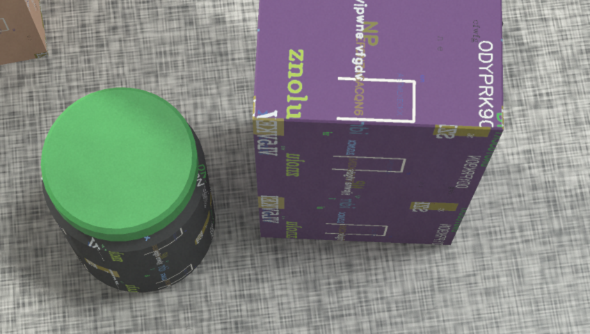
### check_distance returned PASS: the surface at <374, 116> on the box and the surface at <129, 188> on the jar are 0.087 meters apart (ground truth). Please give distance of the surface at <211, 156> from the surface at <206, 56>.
It comes to 0.041 meters.

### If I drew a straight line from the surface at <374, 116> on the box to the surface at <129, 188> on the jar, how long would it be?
0.087 meters

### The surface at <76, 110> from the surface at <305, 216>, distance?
I get 0.089 meters.

